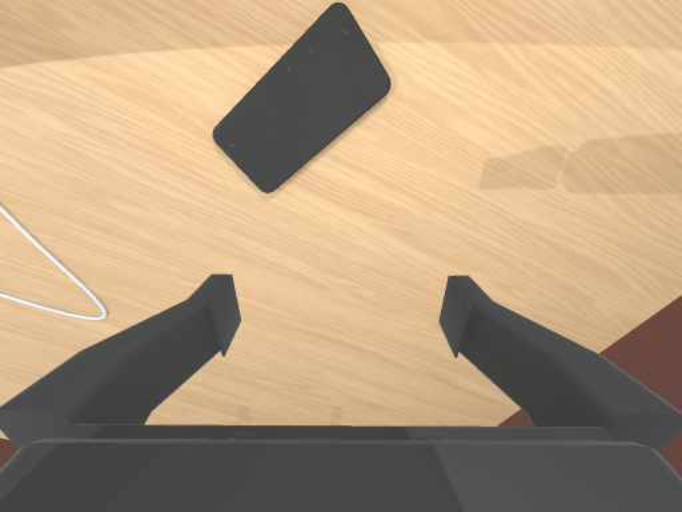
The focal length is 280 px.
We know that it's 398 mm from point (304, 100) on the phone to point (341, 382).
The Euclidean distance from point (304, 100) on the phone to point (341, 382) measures 398 mm.
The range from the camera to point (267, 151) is 270 mm.
